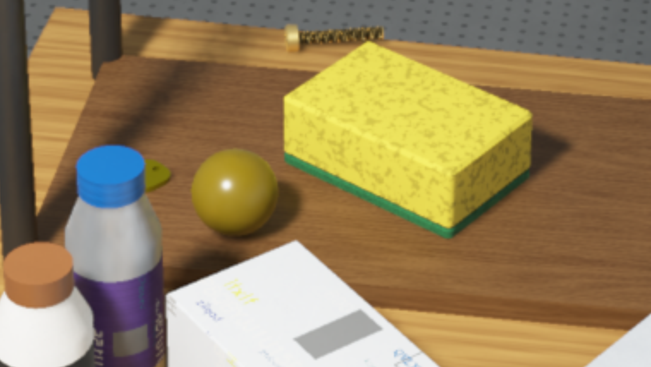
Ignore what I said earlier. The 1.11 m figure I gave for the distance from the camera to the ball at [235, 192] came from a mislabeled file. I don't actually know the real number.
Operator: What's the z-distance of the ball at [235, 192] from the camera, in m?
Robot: ~1.27 m
